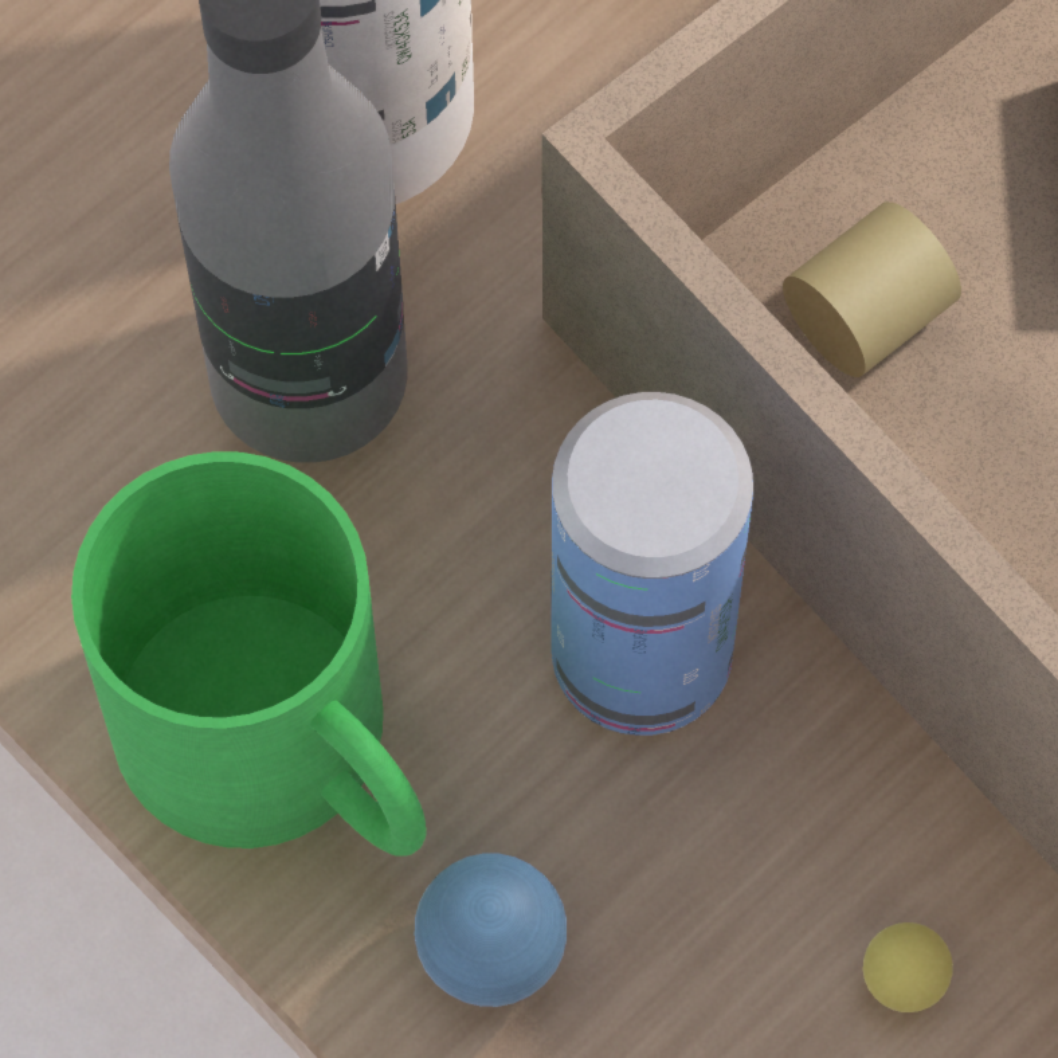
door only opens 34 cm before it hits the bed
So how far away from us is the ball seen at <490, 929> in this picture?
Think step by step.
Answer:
Physical size ≈ 4.2 cm
Edges: (415, 930), (565, 930)
Size in the image = 565 − 415 = 150 px
Focal length ≈ 4020 px
Depth = focal length × physical size / size in the image = 4020 × 4.2 / 150 = 112.6 cm
